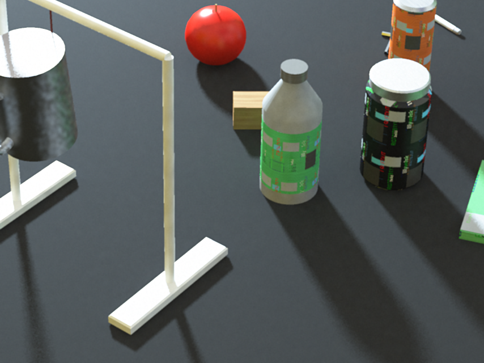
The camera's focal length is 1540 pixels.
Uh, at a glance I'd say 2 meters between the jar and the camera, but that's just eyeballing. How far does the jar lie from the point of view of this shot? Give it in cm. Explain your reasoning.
Real span ≈ 7.4 cm
Edge pixels: (363, 121), (428, 127)
Apparent span = sqrt((428 - 363)^2 + (127 - 121)^2) = 65 px
Distance = focal length * real span / apparent span = 1540 * 7.4 / 65 = 175.3 cm
